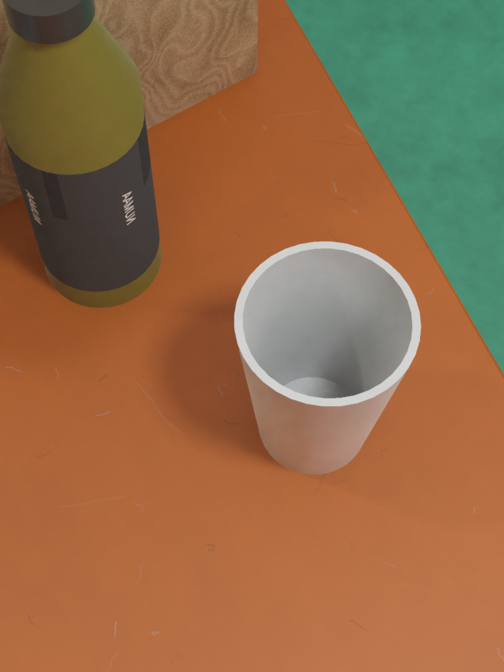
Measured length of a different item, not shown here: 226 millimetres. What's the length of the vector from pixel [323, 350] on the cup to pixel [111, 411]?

96 millimetres.

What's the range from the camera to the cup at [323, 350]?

466 millimetres.

